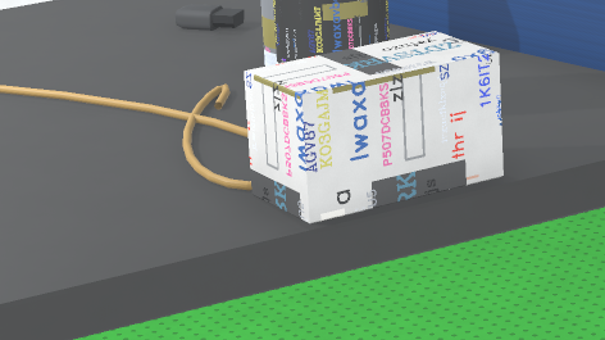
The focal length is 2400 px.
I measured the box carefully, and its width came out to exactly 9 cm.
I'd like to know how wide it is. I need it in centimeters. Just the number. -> 9
